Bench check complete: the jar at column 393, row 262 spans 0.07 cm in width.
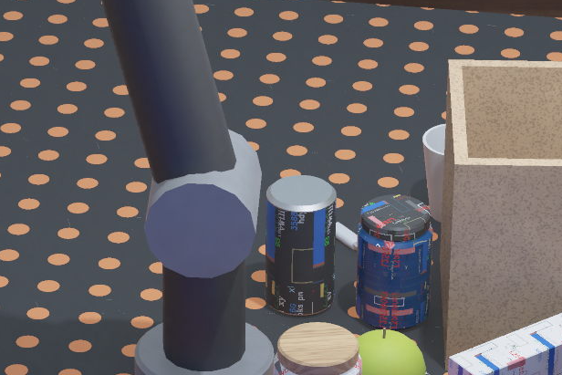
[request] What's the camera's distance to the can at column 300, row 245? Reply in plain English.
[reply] That's 3.09 meters.
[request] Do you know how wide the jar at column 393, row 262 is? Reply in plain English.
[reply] I think there's been a mix-up: it looks like 0.07 meters, not 0.07 cm.
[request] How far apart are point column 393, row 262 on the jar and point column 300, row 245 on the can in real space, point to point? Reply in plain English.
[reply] Roughly 0.09 meters.
